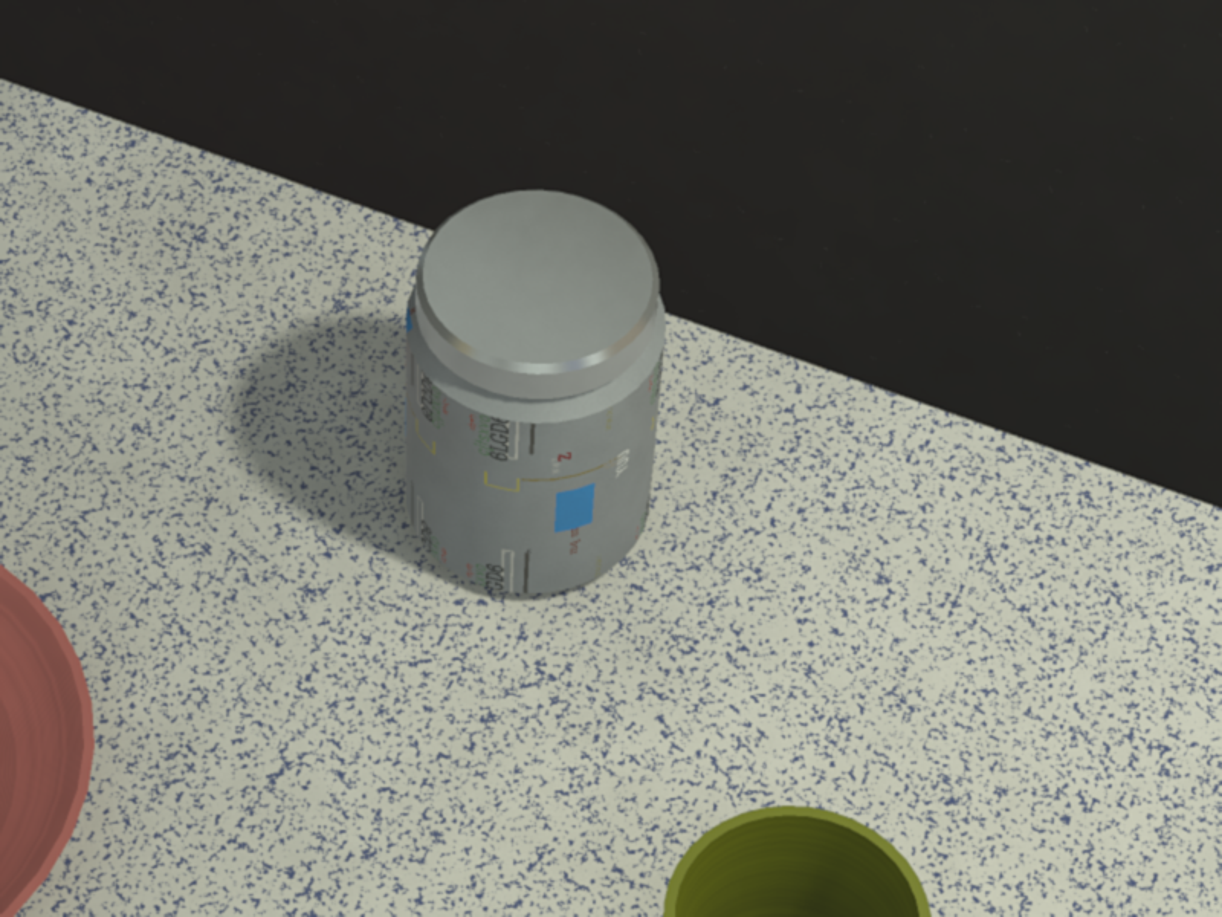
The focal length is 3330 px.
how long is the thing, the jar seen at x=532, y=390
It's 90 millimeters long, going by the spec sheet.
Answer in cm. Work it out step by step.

Physical span ≈ 9.0 cm (from the question)
There's nothing to calculate: the length is 9.0 cm.
